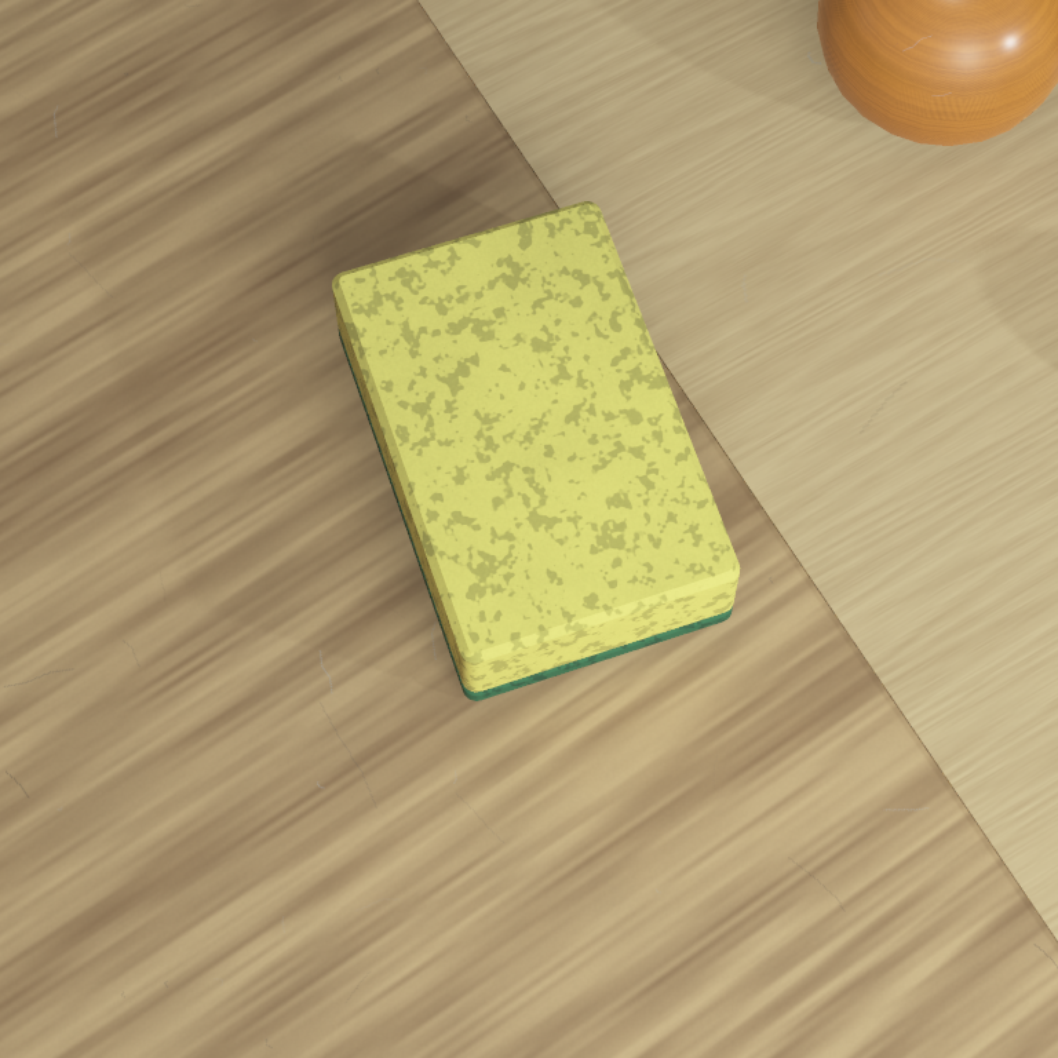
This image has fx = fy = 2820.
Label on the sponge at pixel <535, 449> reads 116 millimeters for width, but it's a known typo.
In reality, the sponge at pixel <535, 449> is 72 millimeters wide.
